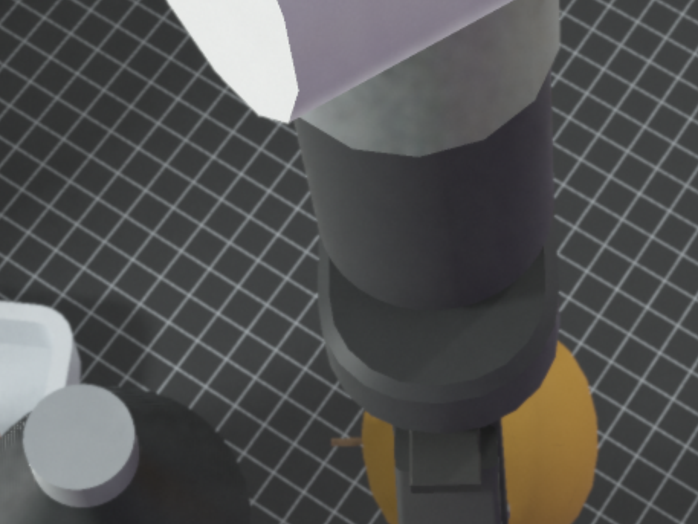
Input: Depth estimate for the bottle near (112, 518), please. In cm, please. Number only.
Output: 55.3
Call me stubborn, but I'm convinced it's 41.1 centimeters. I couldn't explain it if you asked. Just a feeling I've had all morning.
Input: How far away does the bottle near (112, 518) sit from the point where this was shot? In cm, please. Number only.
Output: 55.3
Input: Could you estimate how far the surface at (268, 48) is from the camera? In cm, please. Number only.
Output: 34.9
